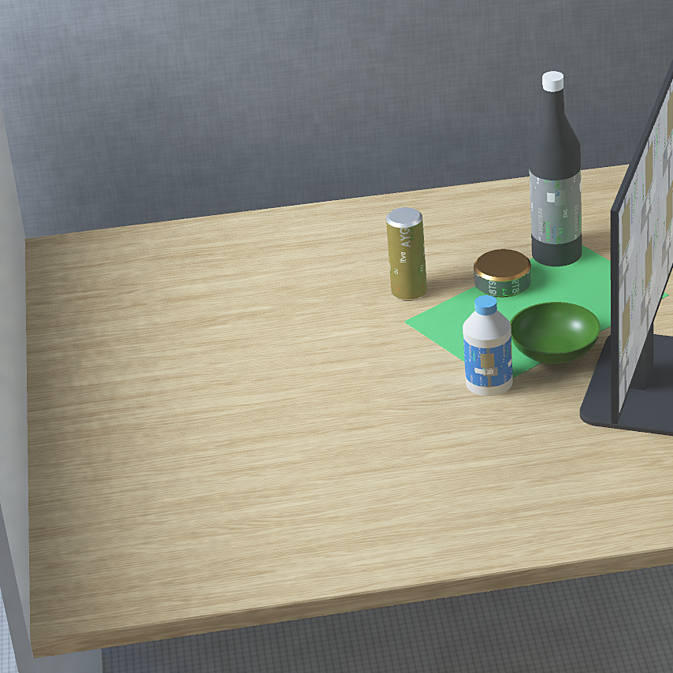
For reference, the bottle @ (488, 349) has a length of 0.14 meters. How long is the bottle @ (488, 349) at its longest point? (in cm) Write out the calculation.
Actual size: about 14.0 cm (as stated)
No estimate is needed, so the answer is 14.0 cm.
